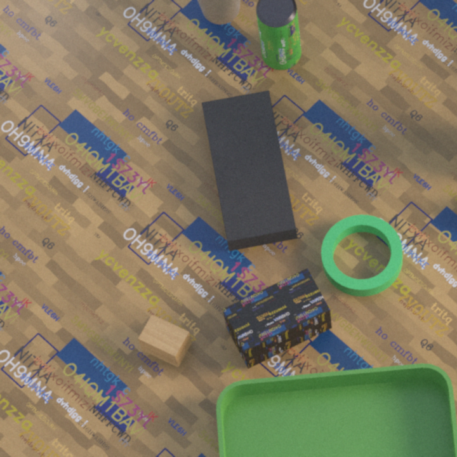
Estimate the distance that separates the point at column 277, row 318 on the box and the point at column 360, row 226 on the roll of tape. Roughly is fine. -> 0.2 metres
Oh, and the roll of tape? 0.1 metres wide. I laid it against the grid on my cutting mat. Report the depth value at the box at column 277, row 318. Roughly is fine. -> 3.3 metres
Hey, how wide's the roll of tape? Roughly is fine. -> 0.1 metres
